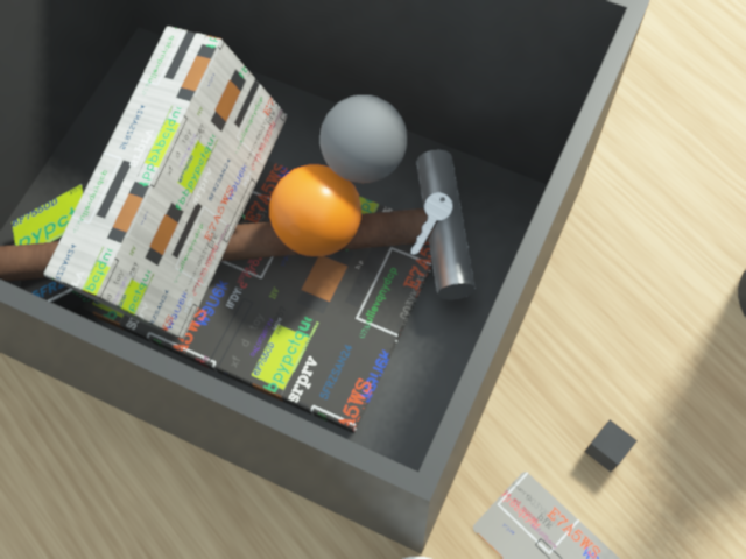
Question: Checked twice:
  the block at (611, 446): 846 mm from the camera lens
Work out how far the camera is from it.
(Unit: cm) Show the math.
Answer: Depth = 84.6 cm, as given
Answer: 84.6 cm
